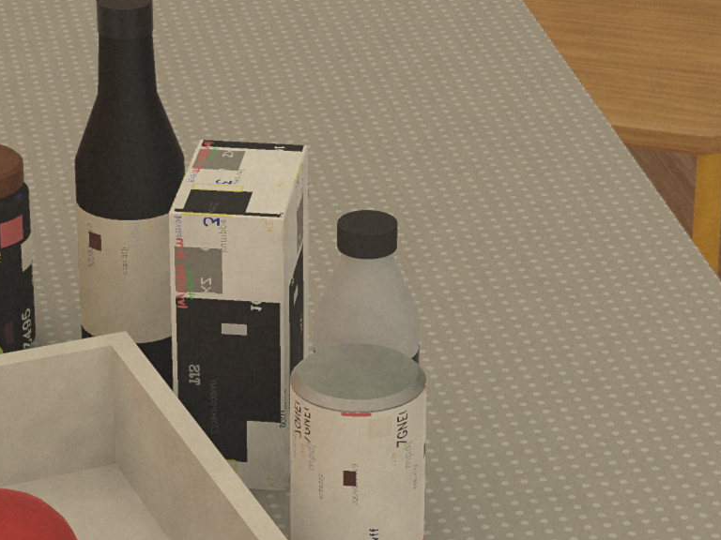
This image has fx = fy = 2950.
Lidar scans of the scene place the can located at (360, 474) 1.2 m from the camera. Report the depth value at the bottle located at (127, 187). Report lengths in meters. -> It's 1.35 m away.
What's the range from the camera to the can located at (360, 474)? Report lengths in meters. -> That's given as 1.2 m.
